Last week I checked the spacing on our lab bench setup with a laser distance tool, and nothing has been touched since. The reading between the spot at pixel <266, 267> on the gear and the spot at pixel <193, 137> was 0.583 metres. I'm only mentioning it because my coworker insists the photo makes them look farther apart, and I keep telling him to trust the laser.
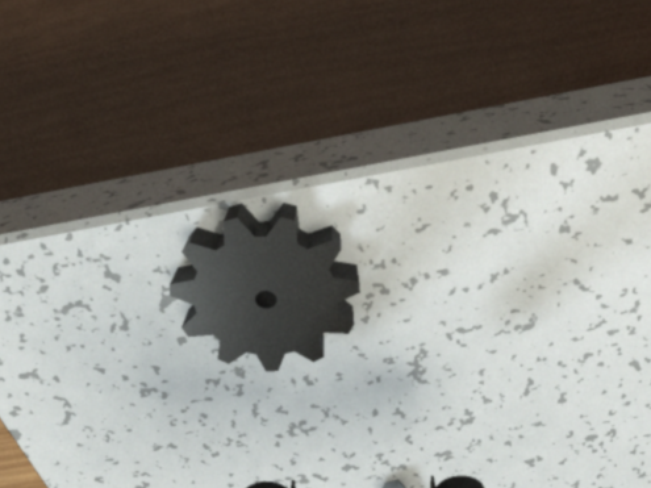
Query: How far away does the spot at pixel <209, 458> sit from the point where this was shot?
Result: 0.145 metres
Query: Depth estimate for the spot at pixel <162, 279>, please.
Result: 0.117 metres
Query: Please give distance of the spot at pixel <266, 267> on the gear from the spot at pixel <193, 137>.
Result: 0.583 metres
